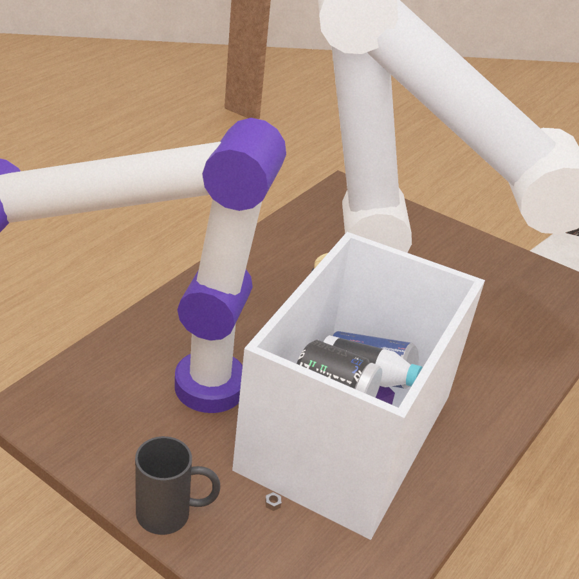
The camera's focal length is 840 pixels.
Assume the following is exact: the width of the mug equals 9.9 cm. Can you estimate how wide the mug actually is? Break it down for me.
Actual size = 9.9 cm, as given
No estimate is needed, so the answer is 9.9 cm.
